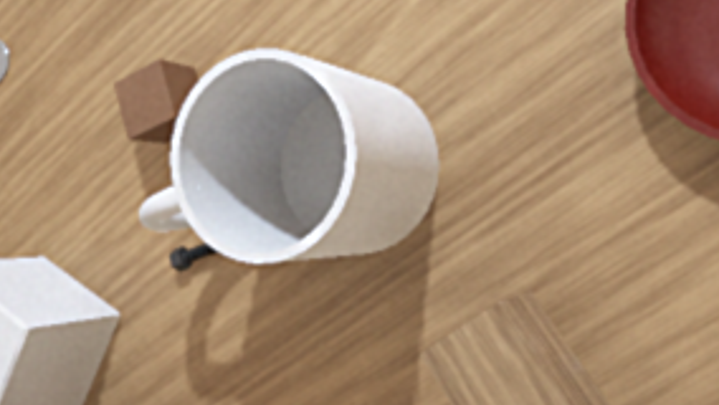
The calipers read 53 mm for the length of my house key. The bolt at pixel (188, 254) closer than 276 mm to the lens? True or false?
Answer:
False.
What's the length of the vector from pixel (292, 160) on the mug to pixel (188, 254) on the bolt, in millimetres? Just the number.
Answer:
64
